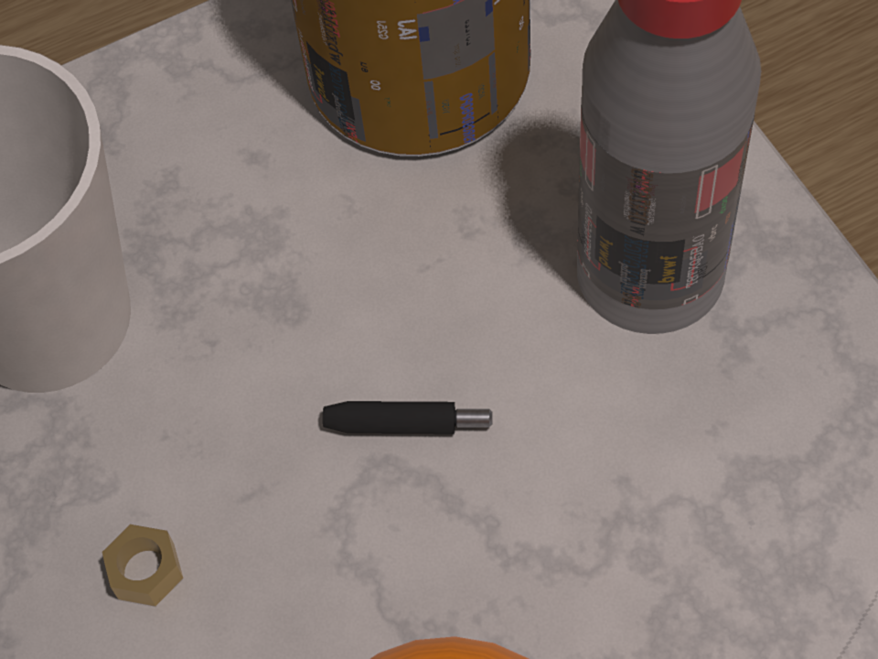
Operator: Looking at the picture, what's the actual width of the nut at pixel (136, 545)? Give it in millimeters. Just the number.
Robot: 20
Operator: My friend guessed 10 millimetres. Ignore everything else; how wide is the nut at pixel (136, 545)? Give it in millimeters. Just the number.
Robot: 20
